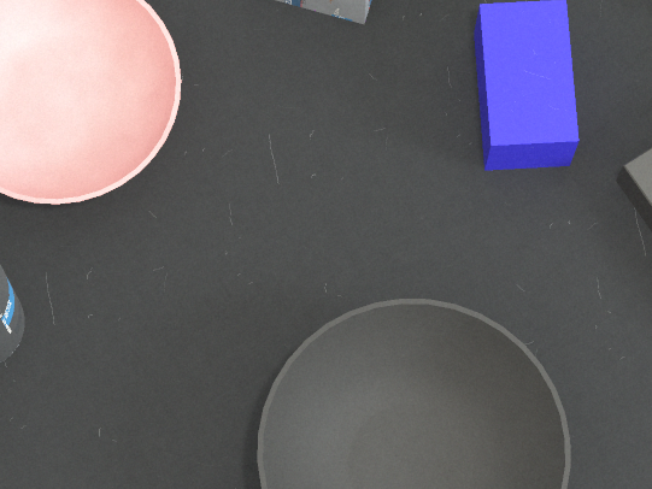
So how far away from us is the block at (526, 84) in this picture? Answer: About 4.3 feet.
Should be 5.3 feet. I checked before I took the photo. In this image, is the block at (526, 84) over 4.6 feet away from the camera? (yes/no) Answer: Yes.
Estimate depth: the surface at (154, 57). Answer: About 5.4 feet.
